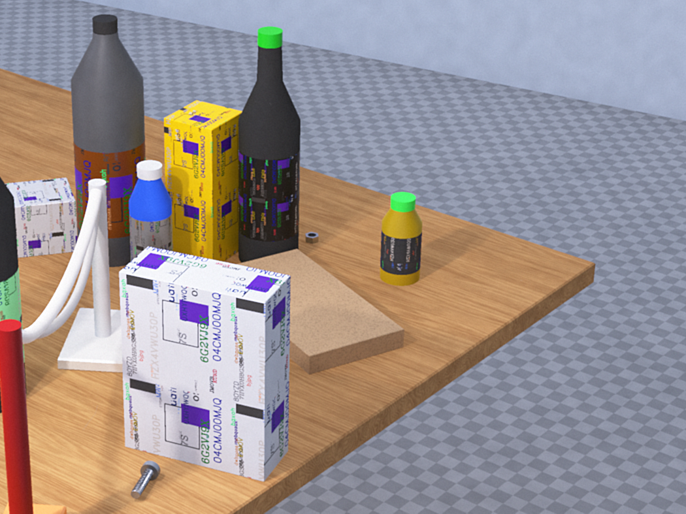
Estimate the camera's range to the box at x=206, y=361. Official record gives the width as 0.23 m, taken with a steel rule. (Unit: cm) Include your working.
True size = 23.0 cm, as given
Edge pixels: (122, 363), (289, 365)
Apparent size = √((289 - 122)² + (365 - 363)²) = 167 px
Focal length ≈ 1760 px
Distance = focal length × true size / apparent size = 1760 × 23.0 / 167 = 242.4 cm
